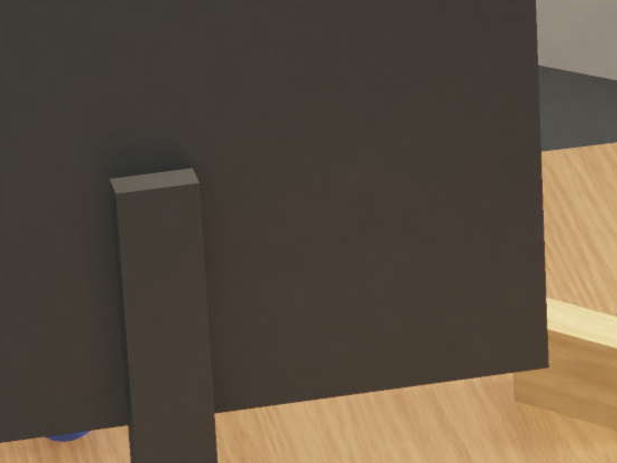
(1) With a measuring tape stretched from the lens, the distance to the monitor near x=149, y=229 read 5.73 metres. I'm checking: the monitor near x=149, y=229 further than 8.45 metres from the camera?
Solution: No.
